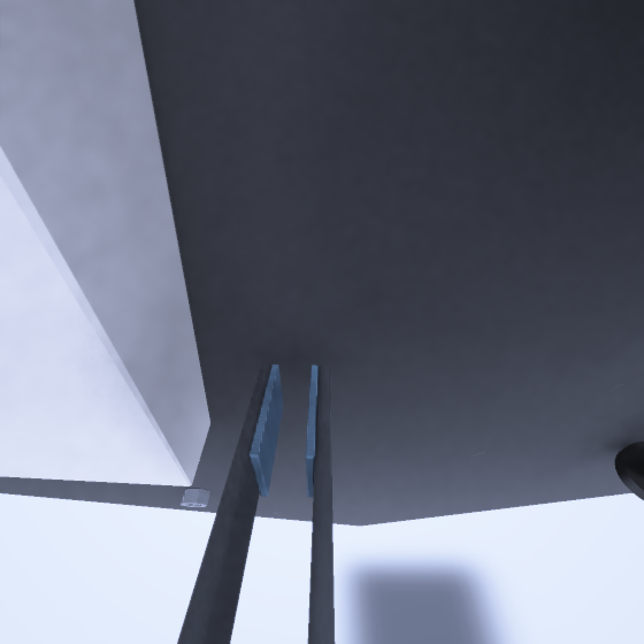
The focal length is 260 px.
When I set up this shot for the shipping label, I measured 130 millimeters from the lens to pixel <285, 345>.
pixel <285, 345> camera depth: 130 millimeters.
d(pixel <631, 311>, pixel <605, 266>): 38 millimeters.
